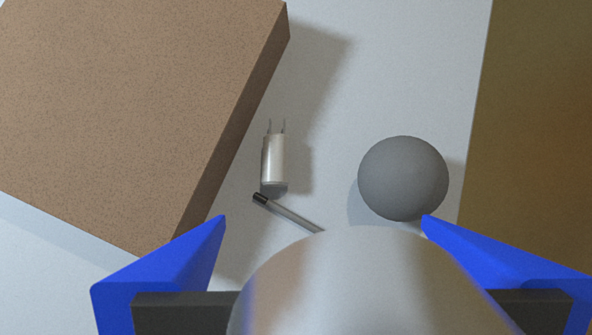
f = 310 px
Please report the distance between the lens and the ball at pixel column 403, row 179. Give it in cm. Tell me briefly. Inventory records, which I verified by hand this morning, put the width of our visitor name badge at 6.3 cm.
In camera coordinates, the ball at pixel column 403, row 179 has a depth of 20.8 cm.
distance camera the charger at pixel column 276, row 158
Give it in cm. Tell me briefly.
Along the camera's viewing axis, the charger at pixel column 276, row 158 is 25.8 cm out.
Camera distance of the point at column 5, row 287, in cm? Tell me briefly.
The depth of the point at column 5, row 287 is 27.4 cm.
